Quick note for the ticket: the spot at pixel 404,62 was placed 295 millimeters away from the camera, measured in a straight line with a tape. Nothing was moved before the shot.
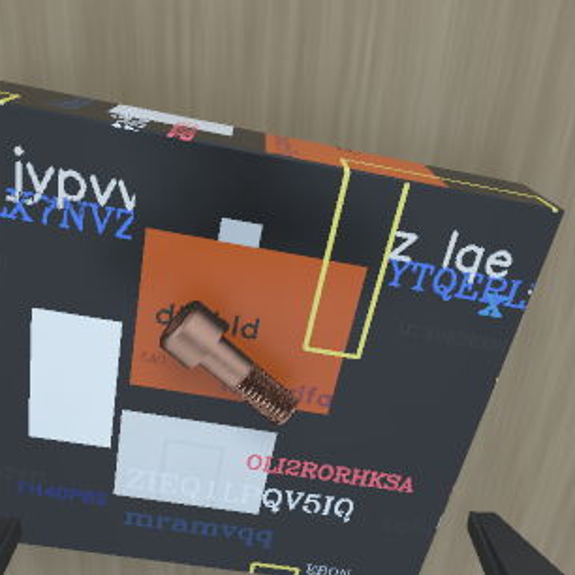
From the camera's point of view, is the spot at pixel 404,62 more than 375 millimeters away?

No

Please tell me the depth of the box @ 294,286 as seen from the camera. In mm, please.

278 millimeters

